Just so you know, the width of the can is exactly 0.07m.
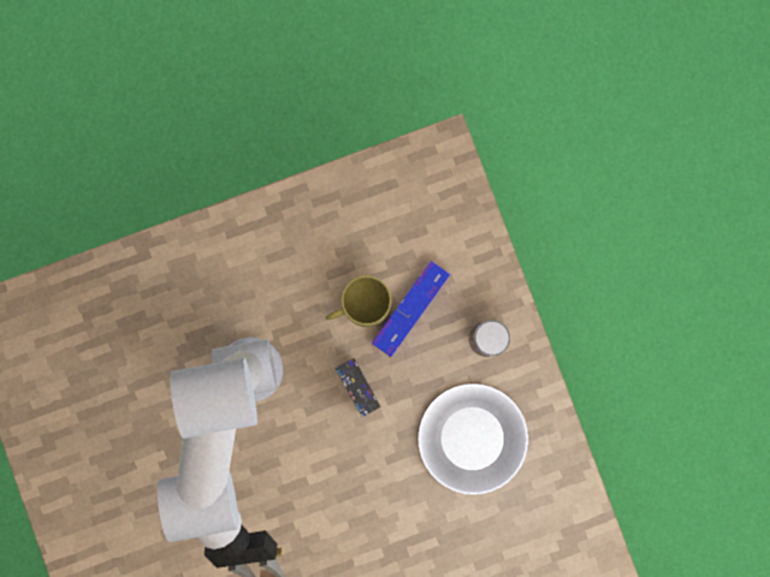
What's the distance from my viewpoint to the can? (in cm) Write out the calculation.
Physical size = 7.0 cm (given)
Opposite edges: (469, 338), (509, 338)
Size in pixels = 509 - 469 = 40 px
Focal length ~ 1290 px
Distance from the camera = focal length * physical size / size in pixels = 1290 * 7.0 / 40 = 225.8 cm
